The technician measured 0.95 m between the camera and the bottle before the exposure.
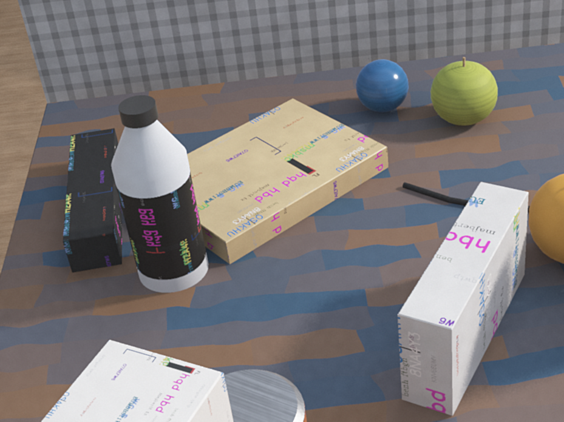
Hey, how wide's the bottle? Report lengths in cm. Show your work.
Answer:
Distance from the camera = 95.0 cm (given)
Edges: (119, 201), (192, 186)
Size in pixels = sqrt((192 - 119)^2 + (201 - 186)^2) = 75 px
Focal length: about 990 px
Real size = distance from the camera * size in pixels / focal length = 95.0 * 75 / 990 = 7.2 cm
